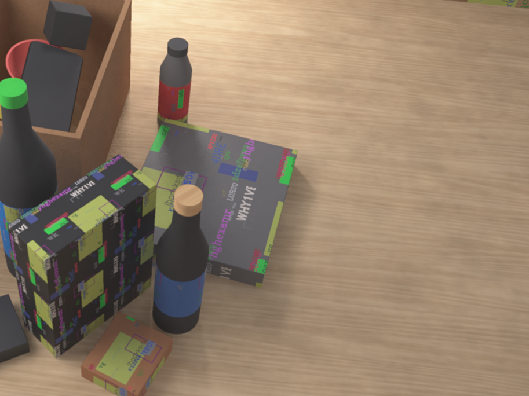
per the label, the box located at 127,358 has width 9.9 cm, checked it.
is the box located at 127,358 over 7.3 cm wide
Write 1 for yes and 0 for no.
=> 1
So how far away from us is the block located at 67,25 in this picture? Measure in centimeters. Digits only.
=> 132.1
